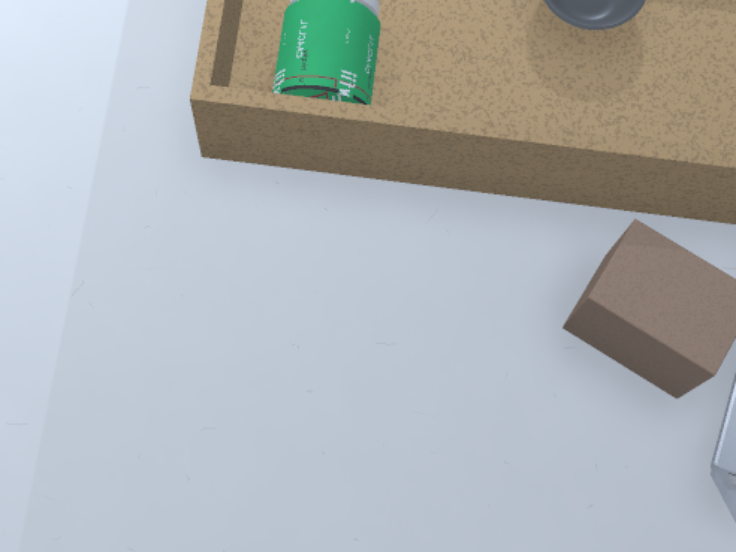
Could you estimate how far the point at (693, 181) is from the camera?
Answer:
960 mm.
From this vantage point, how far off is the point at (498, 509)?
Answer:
971 mm.
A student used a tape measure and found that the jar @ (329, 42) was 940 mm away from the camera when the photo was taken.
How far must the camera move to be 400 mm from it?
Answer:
540 mm.
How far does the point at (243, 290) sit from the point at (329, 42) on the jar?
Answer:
198 mm.
